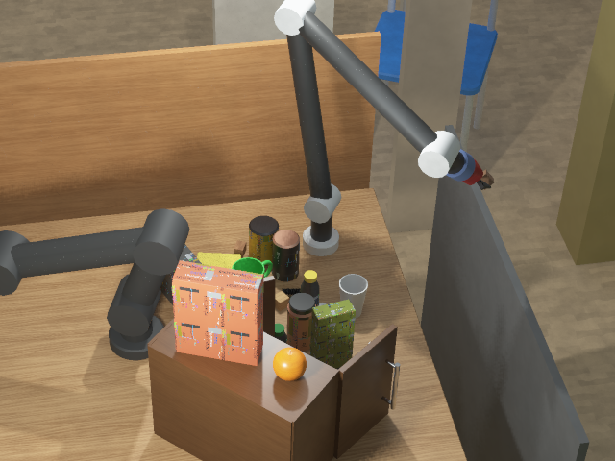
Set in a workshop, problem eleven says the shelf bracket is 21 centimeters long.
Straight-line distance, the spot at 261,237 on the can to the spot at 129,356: 45 centimeters.
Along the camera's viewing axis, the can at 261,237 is 329 centimeters out.
